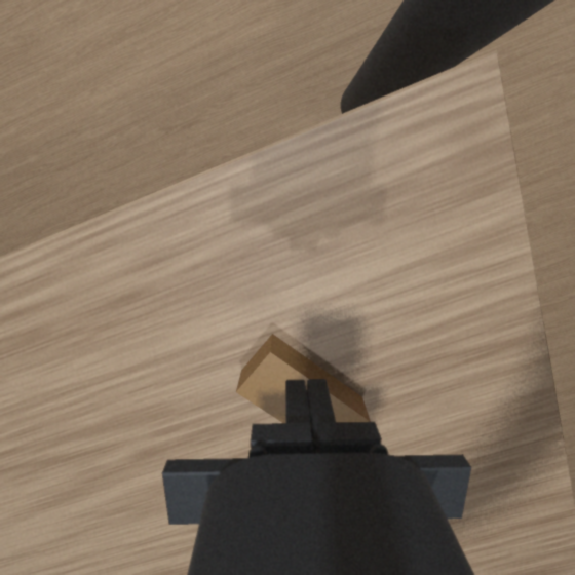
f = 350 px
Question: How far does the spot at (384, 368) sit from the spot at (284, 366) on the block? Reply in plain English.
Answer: Somewhere around 88 mm.

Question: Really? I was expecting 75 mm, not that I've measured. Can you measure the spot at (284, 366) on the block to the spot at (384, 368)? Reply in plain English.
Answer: It comes to 88 mm.

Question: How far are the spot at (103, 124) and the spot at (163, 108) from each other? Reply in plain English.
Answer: That's roughly 147 mm.

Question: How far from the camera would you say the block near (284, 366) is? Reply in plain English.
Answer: I'd say 247 mm.

